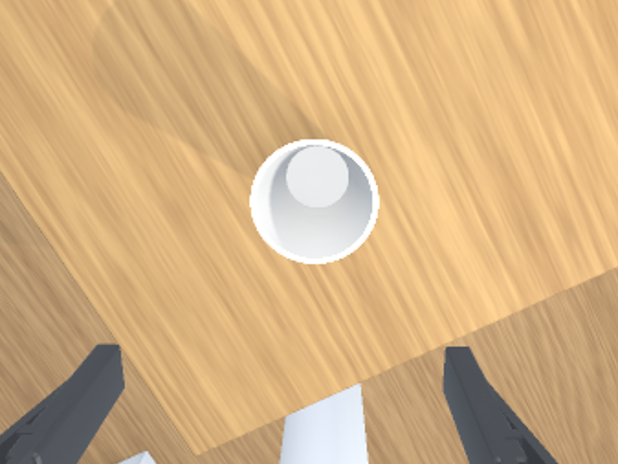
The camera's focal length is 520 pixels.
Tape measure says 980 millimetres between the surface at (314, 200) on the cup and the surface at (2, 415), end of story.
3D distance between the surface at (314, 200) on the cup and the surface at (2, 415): 980 millimetres.
